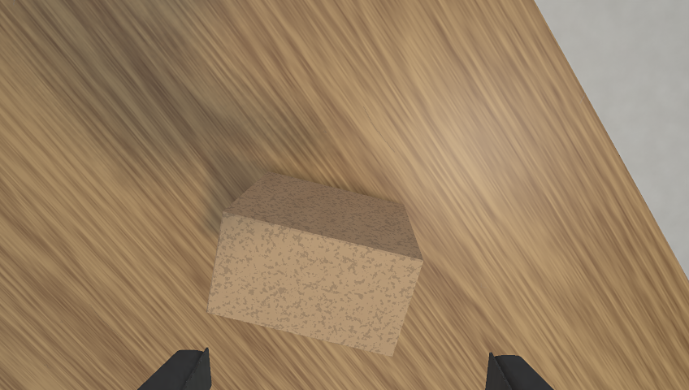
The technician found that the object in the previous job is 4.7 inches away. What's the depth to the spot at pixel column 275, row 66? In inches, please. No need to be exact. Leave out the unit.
10
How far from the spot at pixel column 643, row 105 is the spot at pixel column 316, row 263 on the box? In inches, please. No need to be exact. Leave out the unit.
51
